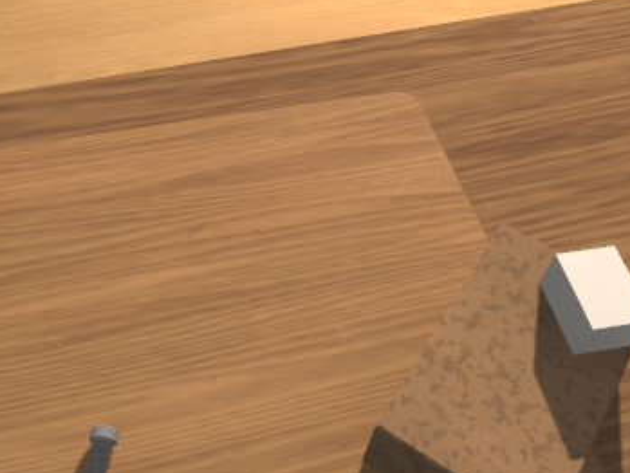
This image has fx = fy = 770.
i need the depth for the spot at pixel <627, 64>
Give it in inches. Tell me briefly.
Around 15.5 inches.
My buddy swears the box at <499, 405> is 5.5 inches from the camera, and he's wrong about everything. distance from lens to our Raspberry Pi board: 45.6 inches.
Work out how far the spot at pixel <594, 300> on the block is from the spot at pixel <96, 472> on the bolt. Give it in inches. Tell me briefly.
Roughly 6.6 inches in a straight line.
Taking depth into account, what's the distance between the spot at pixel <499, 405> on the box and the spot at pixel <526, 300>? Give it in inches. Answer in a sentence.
It comes to 1.6 inches.
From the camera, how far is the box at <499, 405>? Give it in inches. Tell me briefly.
Estimated at 9.6 inches.
